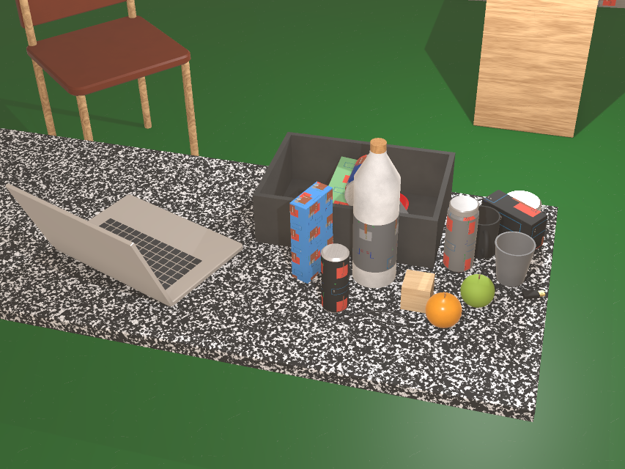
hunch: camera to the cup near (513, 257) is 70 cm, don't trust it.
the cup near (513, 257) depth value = 175 cm.
